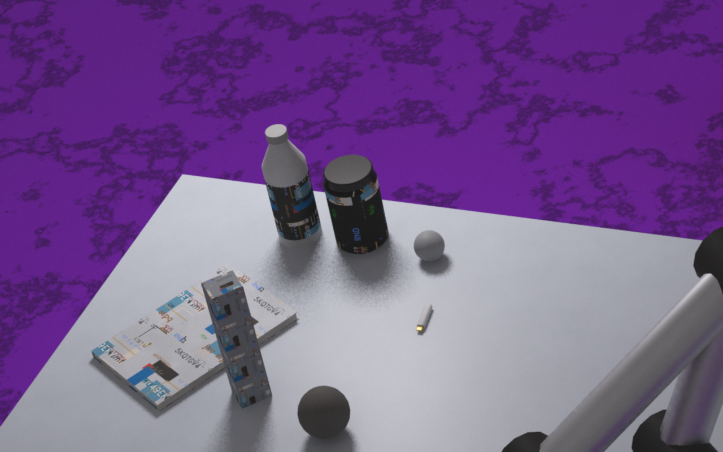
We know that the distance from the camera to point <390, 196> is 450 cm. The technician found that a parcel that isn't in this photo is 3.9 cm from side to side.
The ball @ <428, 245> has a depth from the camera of 282 cm.
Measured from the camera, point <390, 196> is 450 cm away.
